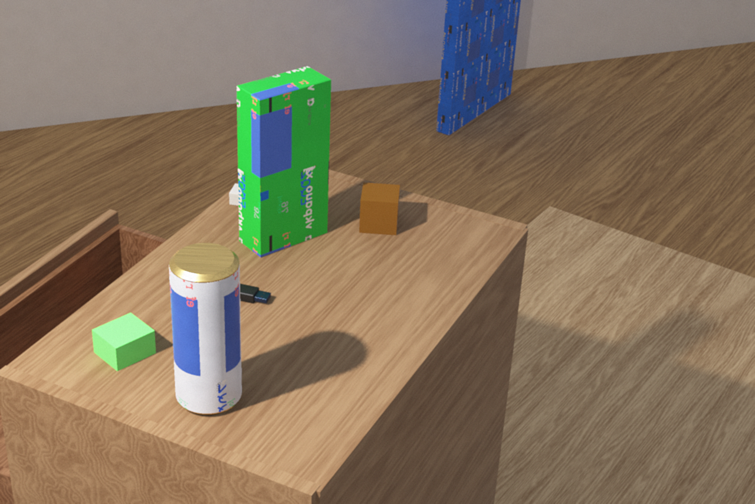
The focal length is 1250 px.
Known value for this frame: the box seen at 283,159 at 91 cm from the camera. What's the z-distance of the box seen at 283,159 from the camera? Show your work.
Distance ≈ 91.0 cm (from the question)
So the depth is 91.0 cm.
